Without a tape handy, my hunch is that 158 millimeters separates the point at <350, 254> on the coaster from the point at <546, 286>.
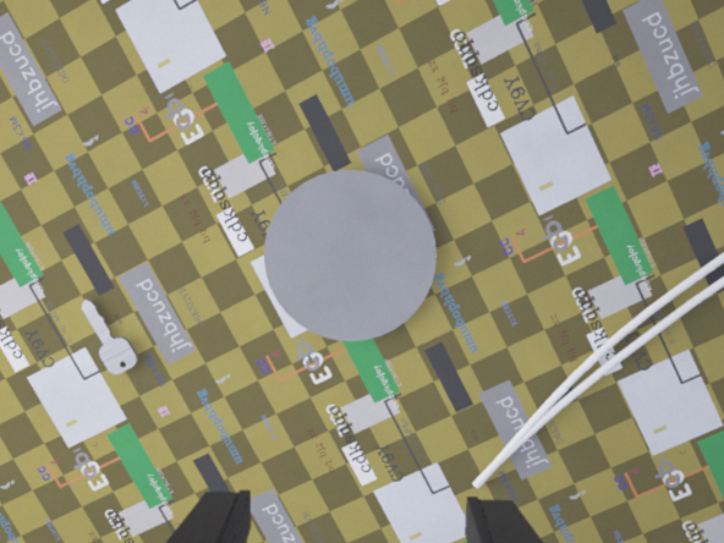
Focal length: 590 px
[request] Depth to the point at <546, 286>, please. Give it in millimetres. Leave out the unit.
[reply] 342
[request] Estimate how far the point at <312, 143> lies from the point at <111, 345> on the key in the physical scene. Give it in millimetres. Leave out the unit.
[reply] 170
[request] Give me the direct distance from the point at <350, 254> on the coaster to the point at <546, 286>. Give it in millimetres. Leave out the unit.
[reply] 113
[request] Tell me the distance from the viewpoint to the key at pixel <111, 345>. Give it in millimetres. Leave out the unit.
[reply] 349
